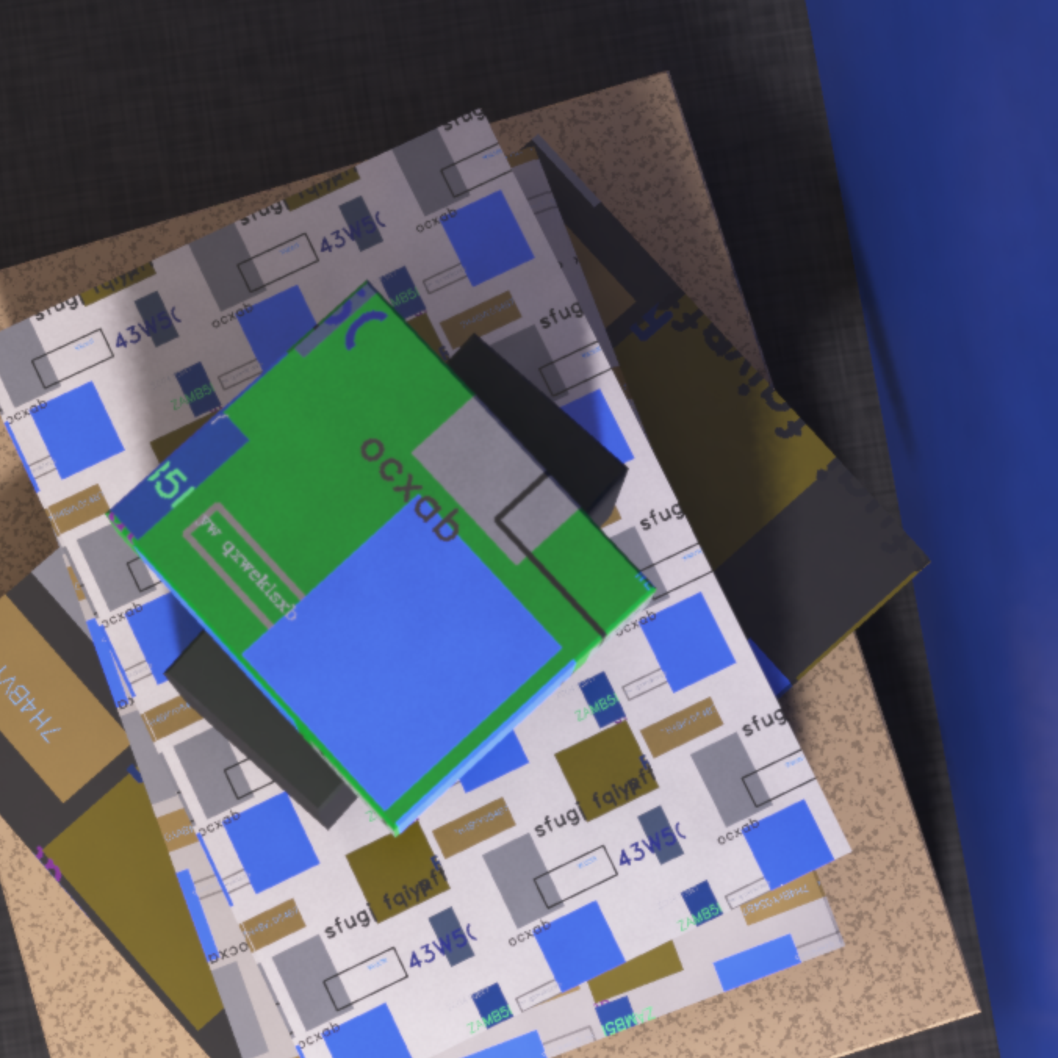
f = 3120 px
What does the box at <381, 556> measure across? approx. 0.087 meters
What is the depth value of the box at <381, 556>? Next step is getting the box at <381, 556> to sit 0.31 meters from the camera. approx. 0.626 meters
